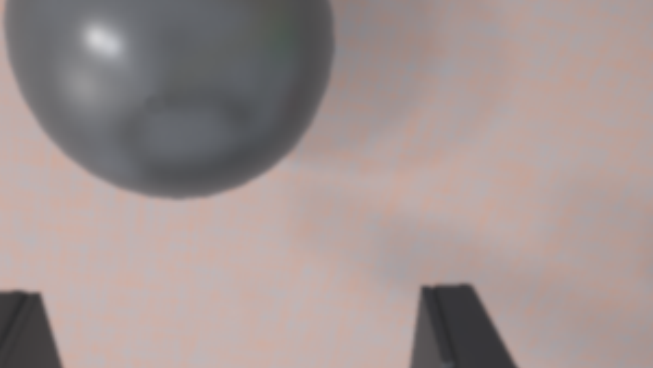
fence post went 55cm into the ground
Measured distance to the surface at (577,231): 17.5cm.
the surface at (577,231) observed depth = 17.5cm
